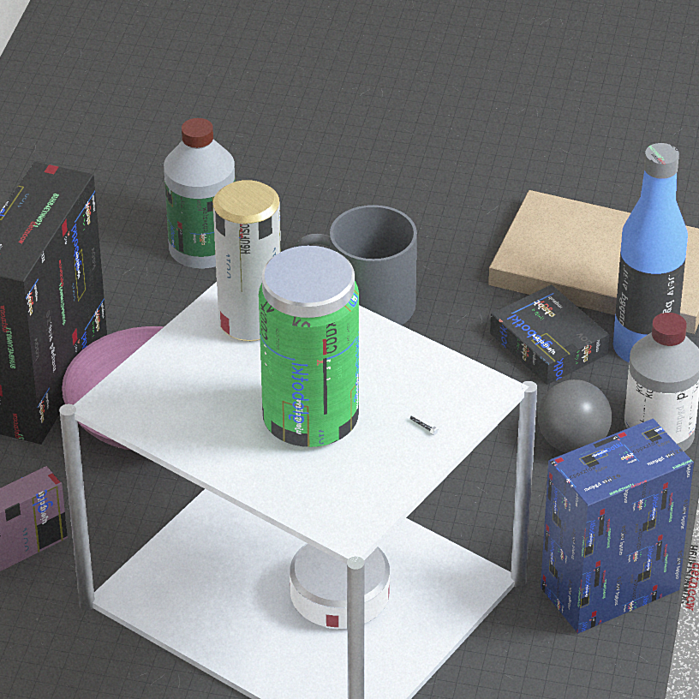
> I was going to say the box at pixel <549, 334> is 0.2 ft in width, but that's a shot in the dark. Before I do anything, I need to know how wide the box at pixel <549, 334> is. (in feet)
0.3 ft
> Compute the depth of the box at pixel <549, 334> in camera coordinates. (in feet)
8.3 ft
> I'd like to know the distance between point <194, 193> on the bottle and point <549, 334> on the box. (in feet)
1.2 ft
